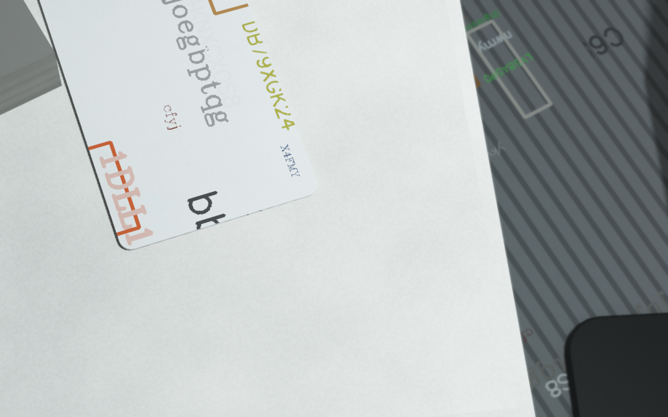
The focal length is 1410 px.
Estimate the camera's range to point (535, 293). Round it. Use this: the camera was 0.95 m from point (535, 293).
The stated value is 0.95 m.
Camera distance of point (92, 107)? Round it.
The depth is 0.38 m.
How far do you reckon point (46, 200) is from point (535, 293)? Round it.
It comes to 0.62 m.
